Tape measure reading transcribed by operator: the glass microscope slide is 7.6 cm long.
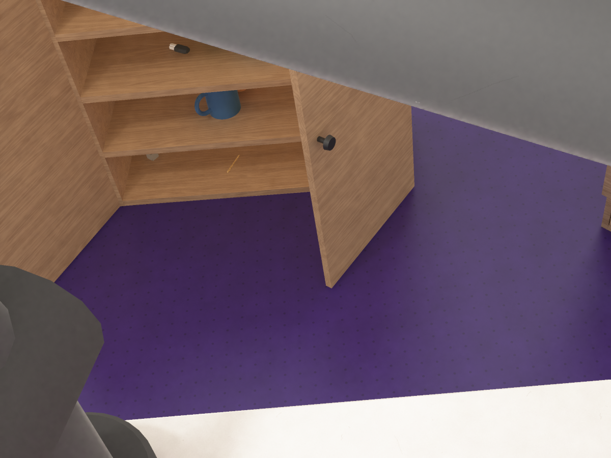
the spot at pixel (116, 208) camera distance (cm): 200
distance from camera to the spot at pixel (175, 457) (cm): 60
